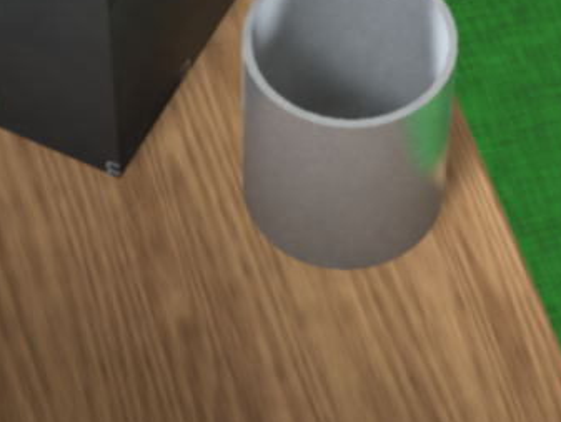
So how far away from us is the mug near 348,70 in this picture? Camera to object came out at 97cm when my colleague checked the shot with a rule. 97cm.
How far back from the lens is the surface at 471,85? 201.4cm.
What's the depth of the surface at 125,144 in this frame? 96.3cm.
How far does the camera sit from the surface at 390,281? 95cm.
